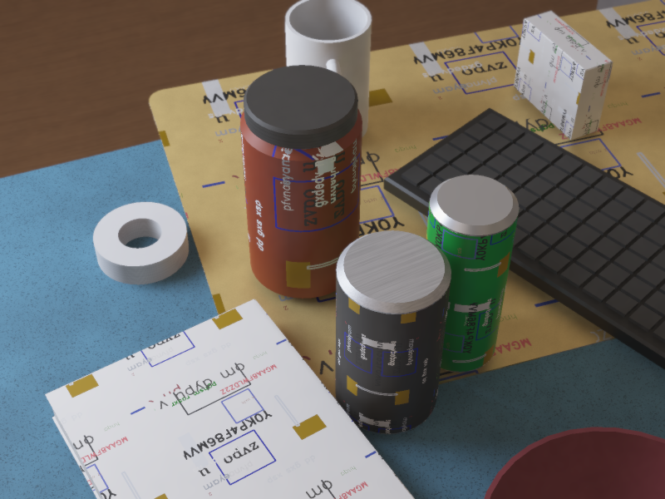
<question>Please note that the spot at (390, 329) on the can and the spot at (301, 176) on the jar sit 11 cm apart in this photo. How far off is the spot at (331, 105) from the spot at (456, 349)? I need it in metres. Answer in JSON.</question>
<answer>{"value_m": 0.154}</answer>
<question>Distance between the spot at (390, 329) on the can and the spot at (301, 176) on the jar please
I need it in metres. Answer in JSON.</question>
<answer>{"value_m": 0.11}</answer>
